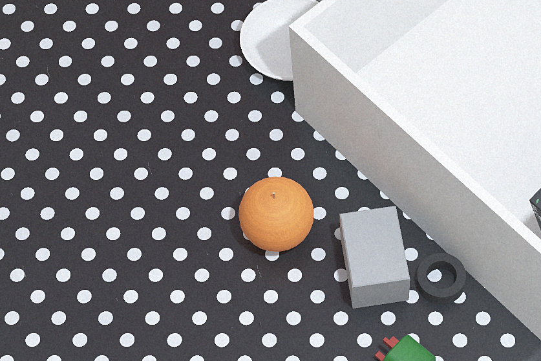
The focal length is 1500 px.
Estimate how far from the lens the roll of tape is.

1.59 meters, roughly.

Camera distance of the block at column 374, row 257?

It's about 1.54 meters away.

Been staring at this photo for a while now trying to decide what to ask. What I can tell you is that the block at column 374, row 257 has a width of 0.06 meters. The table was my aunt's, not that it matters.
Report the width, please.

You said it's 0.06 meters.

